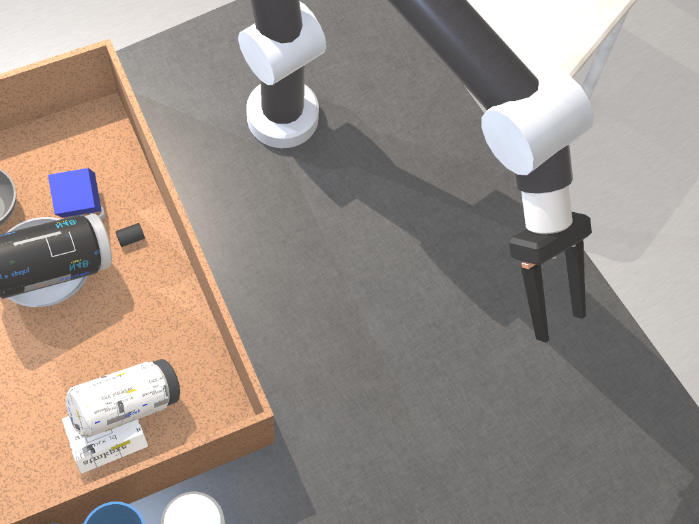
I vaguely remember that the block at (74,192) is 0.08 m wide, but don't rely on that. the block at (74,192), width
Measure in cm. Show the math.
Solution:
Distance from the camera ≈ 152.1 cm
Opposite edges: (52, 196), (97, 189)
Size in the image = √((97 − 52)² + (196 − 189)²) = 46 px
Focal length ≈ 1110 px
Real size = distance from the camera × size in the image ÷ focal length = 152.1 × 46 ÷ 1110 = 6.3 cm
